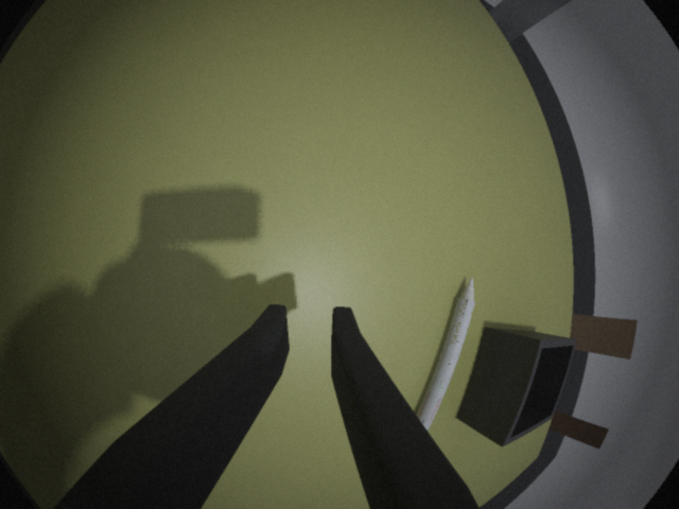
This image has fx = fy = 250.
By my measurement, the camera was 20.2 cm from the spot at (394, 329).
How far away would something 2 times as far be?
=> 40.4 cm
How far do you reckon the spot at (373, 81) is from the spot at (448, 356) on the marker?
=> 28.3 cm
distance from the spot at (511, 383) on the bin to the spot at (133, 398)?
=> 34.7 cm
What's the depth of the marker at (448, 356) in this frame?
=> 20.3 cm
